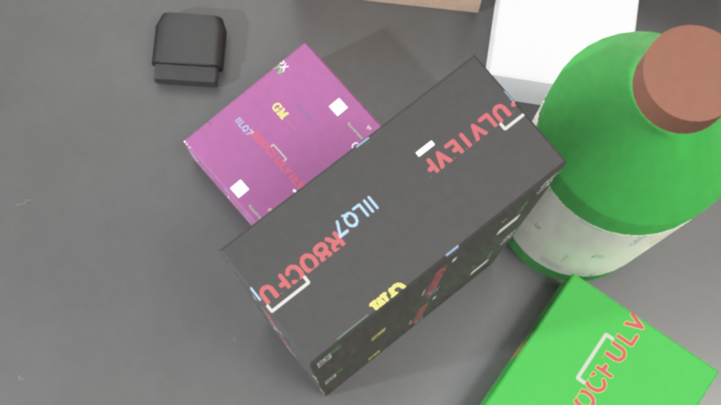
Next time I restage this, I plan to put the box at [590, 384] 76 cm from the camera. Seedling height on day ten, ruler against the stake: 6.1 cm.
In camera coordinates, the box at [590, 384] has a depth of 45.5 cm.
